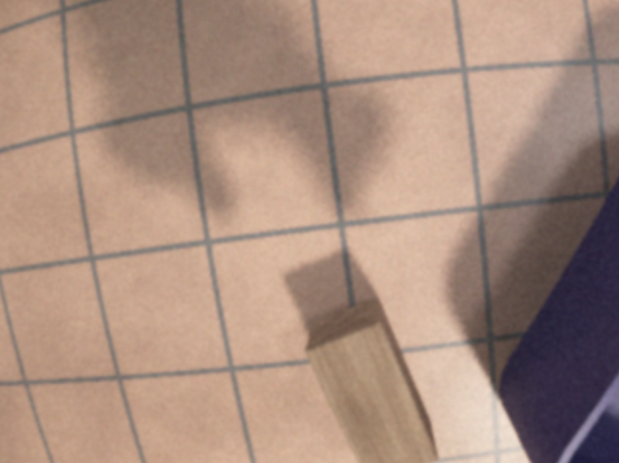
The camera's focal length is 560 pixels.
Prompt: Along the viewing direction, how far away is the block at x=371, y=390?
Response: 20.8 cm.

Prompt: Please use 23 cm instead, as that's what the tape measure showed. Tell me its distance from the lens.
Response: 23 cm.

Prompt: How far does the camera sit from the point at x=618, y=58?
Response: 23.8 cm.

